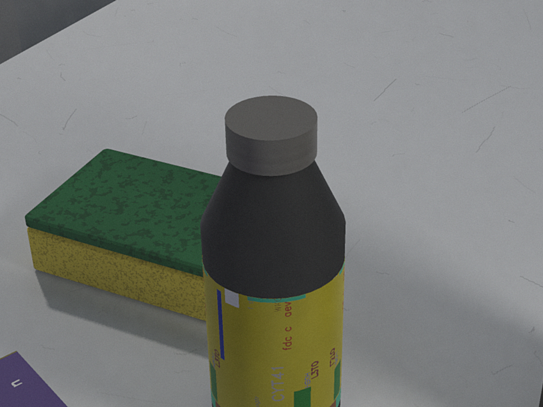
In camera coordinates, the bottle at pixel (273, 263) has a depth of 13.2 inches.
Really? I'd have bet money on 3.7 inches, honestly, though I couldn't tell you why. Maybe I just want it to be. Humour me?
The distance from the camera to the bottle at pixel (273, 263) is 13.2 inches.
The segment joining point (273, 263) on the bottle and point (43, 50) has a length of 16.1 inches.
